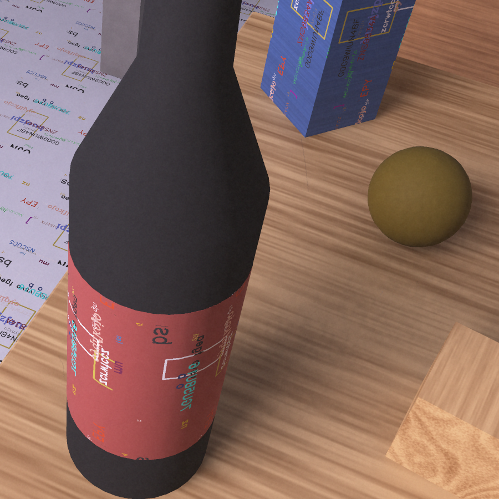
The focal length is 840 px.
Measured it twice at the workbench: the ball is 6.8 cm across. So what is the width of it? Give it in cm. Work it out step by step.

Actual span = 6.8 cm (given)
There's nothing to calculate: the width is 6.8 cm.
